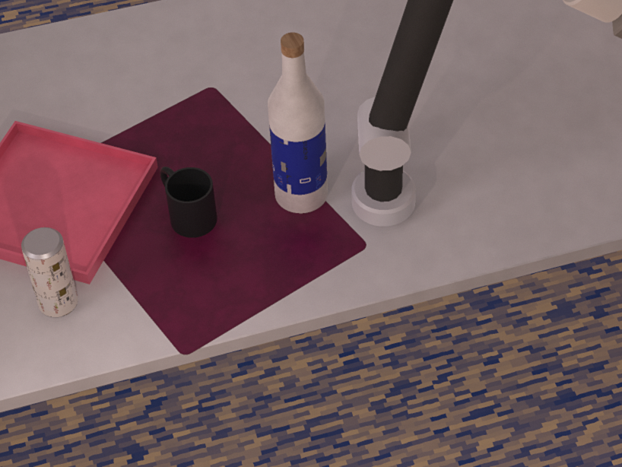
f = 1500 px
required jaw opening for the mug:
0.06 m
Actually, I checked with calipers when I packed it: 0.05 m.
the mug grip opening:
0.05 m
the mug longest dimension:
0.08 m
